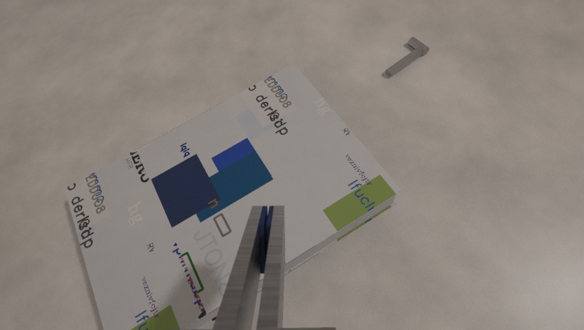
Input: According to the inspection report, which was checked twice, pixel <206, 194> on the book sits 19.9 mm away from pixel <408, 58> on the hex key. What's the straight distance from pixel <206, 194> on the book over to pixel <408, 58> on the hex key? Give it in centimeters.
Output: I think there's been a mix-up: it looks like 19.9 cm, not 19.9 mm.
